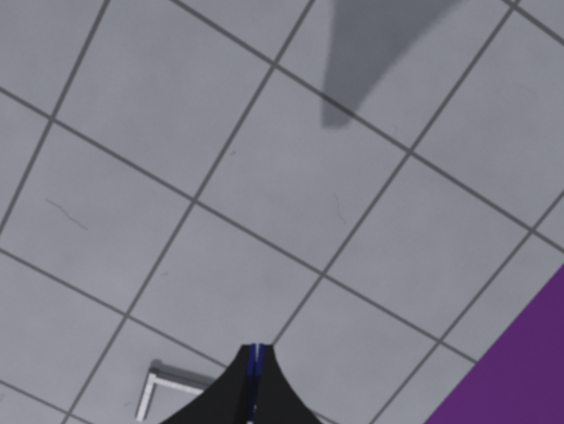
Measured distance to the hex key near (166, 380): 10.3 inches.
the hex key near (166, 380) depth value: 10.3 inches
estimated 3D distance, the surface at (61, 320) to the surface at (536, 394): 9.9 inches
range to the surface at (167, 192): 9.3 inches
